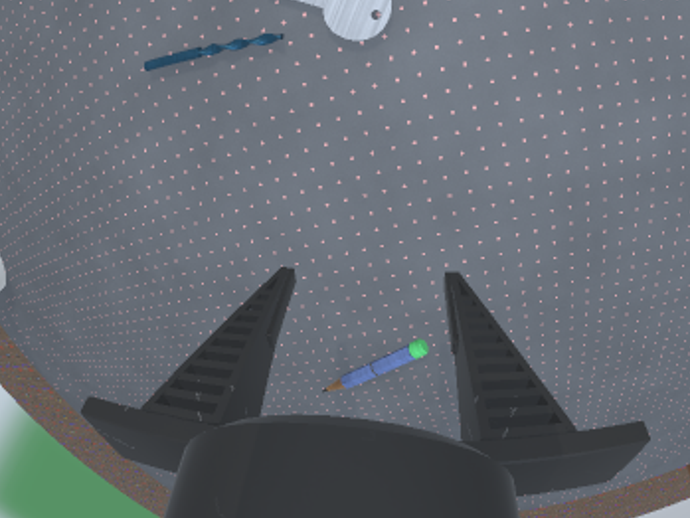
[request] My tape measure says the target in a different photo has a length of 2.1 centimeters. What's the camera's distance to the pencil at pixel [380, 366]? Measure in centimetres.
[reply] 23.1
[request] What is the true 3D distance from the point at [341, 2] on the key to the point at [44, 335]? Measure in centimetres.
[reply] 40.2
